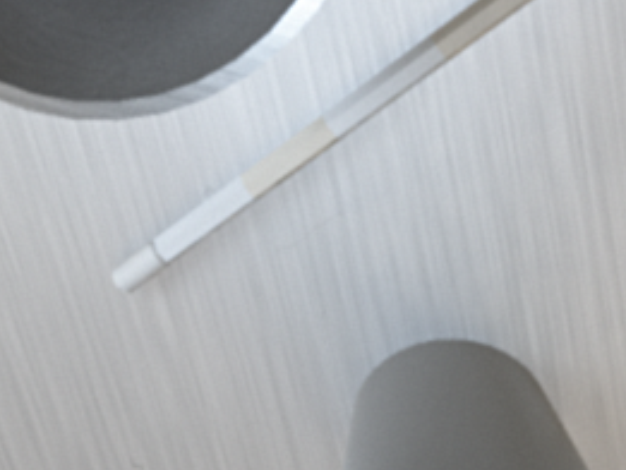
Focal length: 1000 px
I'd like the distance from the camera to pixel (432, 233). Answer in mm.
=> 250 millimeters
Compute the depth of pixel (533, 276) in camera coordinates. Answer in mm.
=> 254 millimeters
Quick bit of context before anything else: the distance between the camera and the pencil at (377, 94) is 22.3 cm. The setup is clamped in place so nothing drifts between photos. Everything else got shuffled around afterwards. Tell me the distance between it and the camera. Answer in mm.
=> 223 millimeters
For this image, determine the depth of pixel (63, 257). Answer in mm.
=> 249 millimeters
